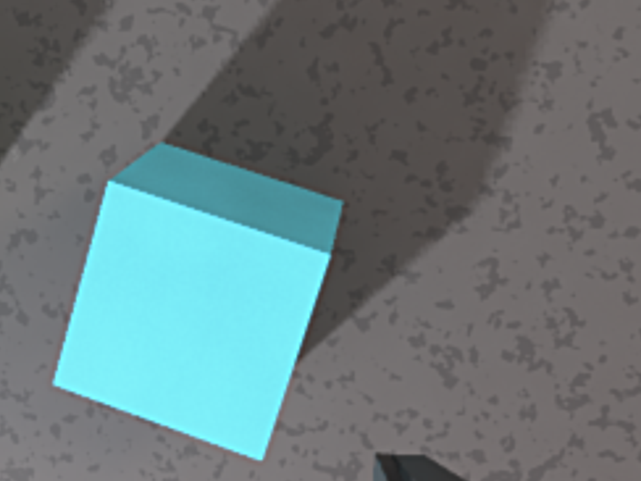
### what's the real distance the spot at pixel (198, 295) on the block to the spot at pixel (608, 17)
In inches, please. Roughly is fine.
4 inches

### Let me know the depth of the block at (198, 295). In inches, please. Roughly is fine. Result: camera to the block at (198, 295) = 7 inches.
7 inches

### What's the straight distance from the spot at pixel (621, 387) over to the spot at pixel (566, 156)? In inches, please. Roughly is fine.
2 inches

